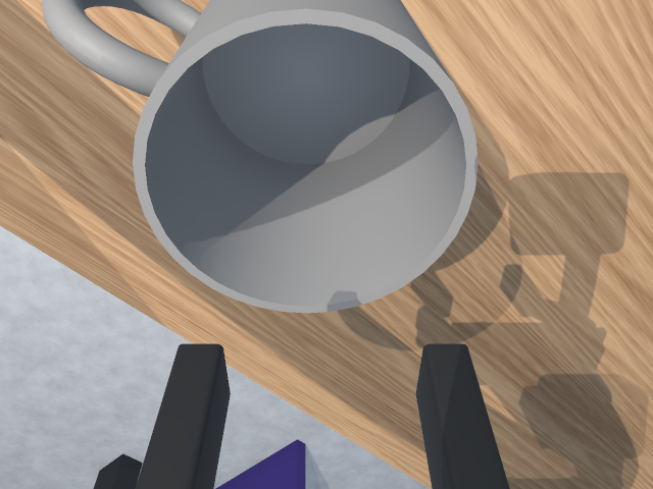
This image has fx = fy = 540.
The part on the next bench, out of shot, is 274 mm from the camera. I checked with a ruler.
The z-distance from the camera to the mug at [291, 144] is 233 mm.
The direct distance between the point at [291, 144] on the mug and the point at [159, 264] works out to 98 mm.
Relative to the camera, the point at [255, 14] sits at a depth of 115 mm.
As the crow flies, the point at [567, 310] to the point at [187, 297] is 212 mm.
